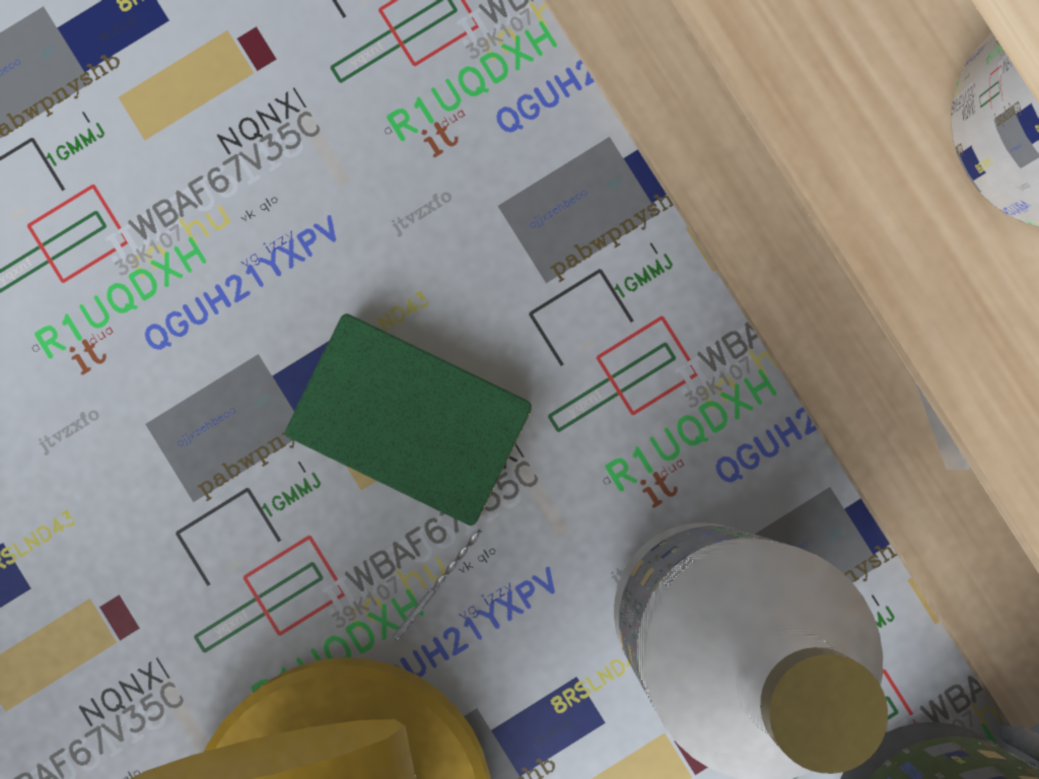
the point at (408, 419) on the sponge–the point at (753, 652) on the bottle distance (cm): 25
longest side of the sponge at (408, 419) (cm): 9
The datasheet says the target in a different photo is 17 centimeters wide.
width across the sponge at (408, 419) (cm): 6
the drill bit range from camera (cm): 73
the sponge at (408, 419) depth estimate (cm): 71
